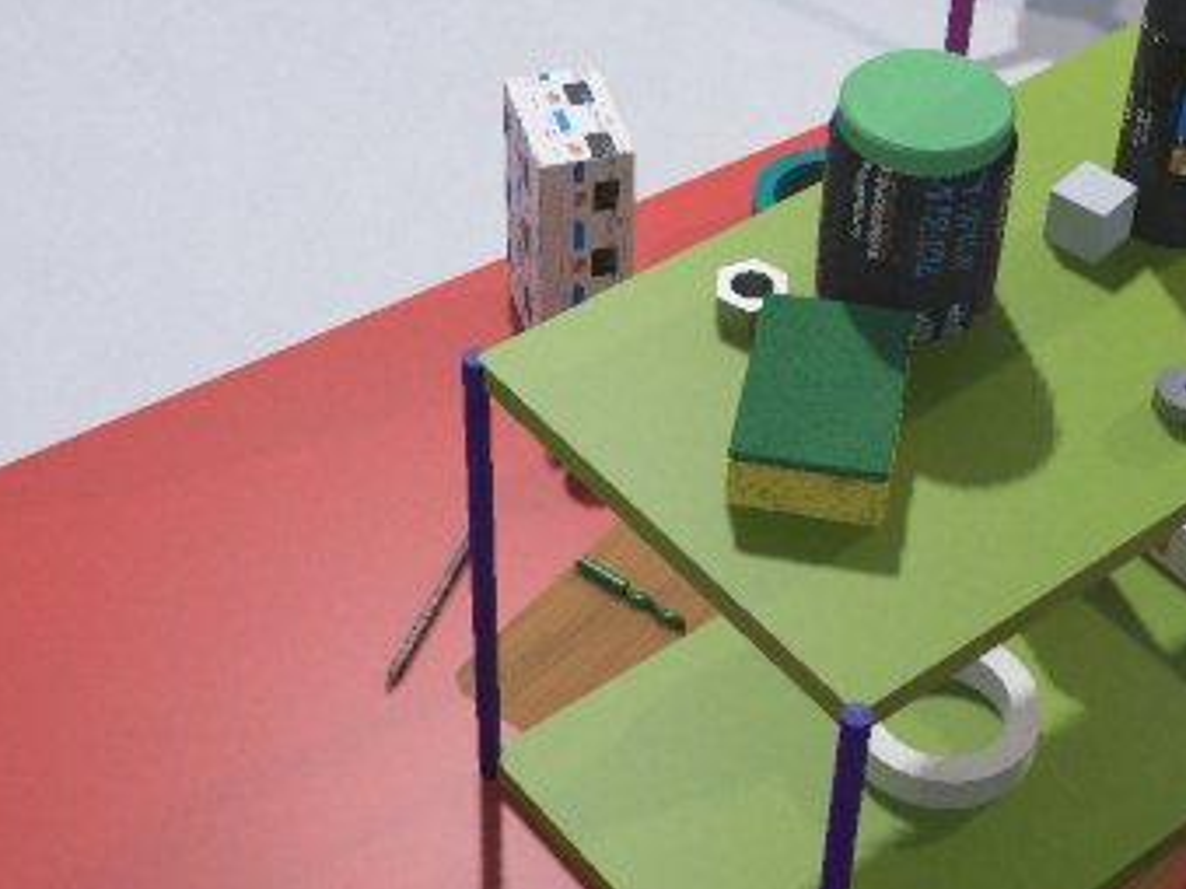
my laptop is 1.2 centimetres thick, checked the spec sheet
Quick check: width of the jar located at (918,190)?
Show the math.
Distance ≈ 106.6 cm
Opposite edges: (824, 178), (1007, 209)
Apparent size = √((1007 − 824)² + (209 − 178)²) = 186 px
Focal length ≈ 2390 px
Real size = distance × apparent size / focal length = 106.6 × 186 / 2390 = 8.3 cm
